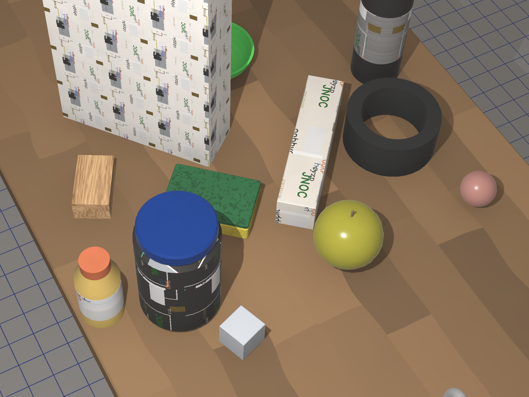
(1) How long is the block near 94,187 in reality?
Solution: 71 mm
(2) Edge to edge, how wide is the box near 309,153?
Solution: 43 mm
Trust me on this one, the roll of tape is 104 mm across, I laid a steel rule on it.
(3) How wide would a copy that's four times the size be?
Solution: 416 mm
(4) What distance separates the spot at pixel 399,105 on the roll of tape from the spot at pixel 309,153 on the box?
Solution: 143 mm
